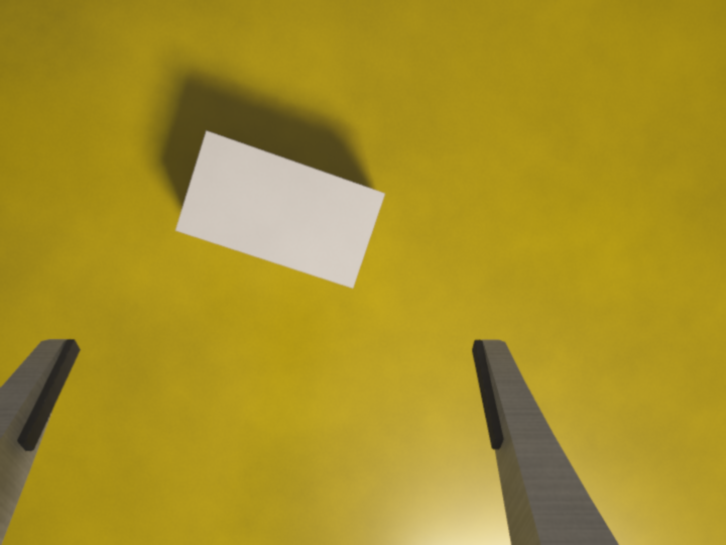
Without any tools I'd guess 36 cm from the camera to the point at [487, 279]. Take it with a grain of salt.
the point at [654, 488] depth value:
28.9 cm
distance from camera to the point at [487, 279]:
26.8 cm
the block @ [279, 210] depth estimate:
22.7 cm
